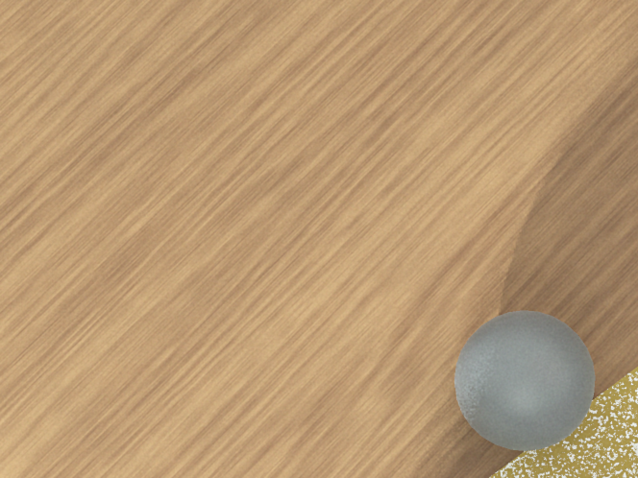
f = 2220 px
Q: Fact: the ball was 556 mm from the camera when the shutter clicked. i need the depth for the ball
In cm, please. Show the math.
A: Depth = 55.6 cm, as given
Answer: 55.6 cm
